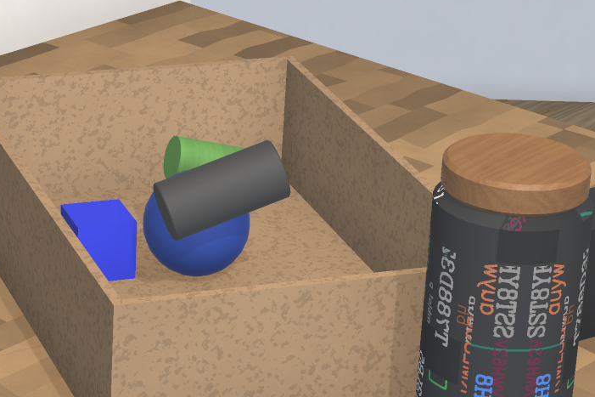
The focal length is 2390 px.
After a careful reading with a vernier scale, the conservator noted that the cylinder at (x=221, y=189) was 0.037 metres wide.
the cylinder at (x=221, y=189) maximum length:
0.081 metres
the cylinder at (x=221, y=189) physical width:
0.037 metres
